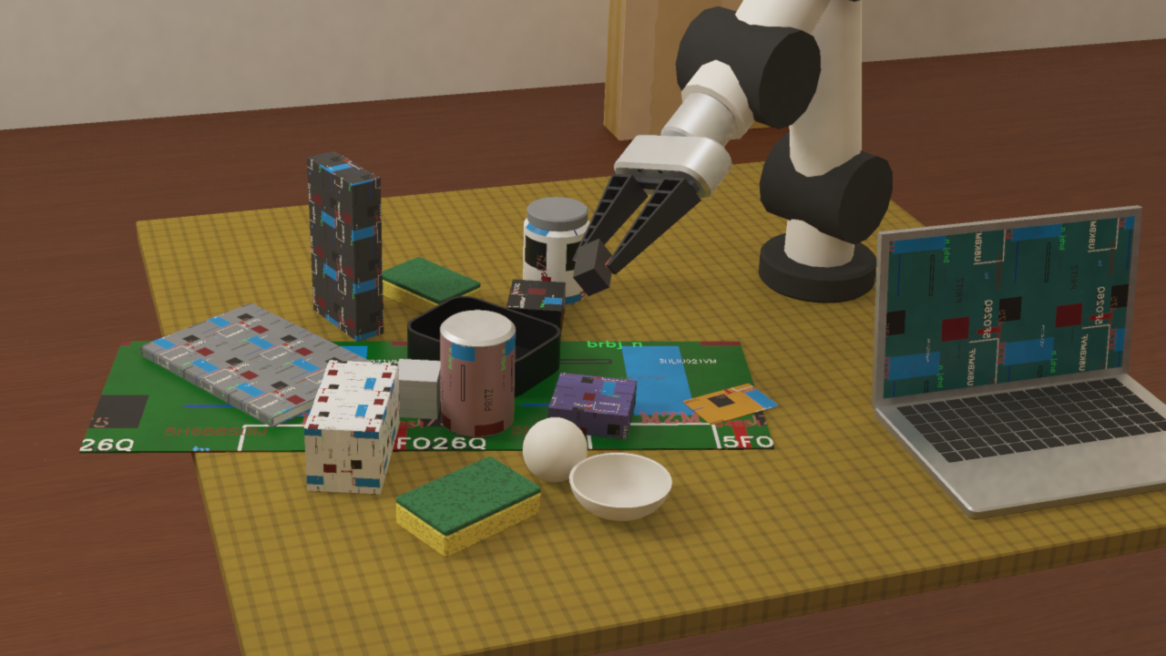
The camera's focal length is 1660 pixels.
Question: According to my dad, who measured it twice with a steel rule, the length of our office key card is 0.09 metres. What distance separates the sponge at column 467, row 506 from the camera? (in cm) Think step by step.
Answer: Physical span ≈ 12.1 cm
Edges: (409, 532), (528, 479)
Span in pixels = √((528 − 409)² + (532 − 479)²) = 130 px
Depth = focal length × physical span / span in pixels = 1660 × 12.1 / 130 = 154.5 cm
